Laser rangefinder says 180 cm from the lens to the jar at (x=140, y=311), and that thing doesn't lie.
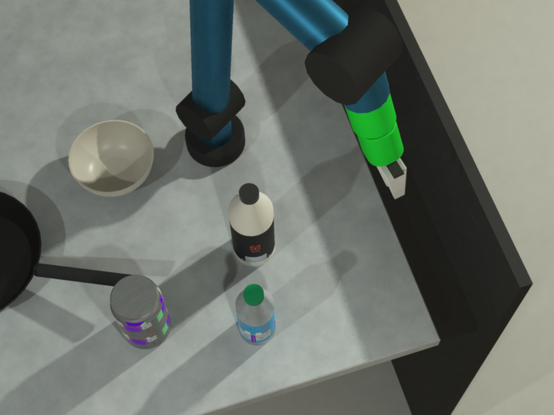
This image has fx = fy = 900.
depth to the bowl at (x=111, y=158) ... 217 cm.
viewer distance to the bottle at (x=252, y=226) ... 186 cm.
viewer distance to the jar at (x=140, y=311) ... 180 cm.
